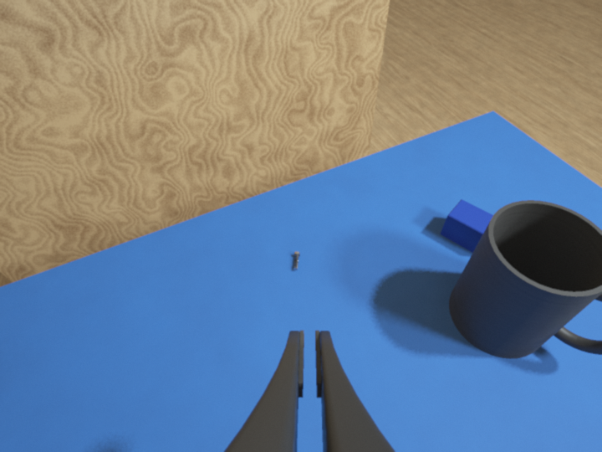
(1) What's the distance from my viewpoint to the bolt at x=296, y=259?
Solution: 360 mm
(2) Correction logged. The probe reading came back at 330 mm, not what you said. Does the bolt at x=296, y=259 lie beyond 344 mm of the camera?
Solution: no
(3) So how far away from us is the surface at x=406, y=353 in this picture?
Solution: 280 mm
